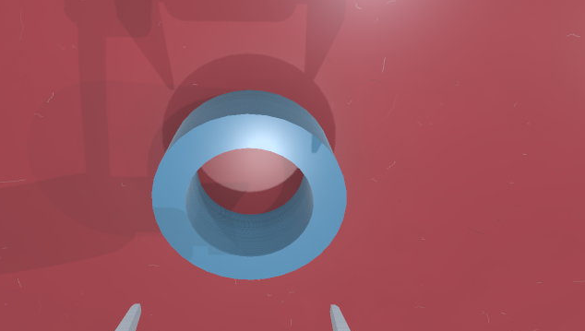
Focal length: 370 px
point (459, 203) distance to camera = 11 inches.
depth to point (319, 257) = 12 inches.
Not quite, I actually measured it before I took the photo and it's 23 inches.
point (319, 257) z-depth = 23 inches.
